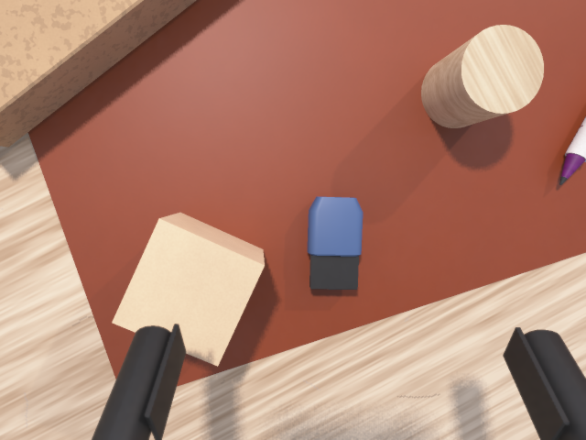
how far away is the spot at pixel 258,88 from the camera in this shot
0.177 metres
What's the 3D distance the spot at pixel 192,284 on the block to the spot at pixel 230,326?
0.02 metres
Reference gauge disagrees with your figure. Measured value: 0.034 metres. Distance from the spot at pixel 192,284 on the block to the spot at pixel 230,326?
0.034 metres
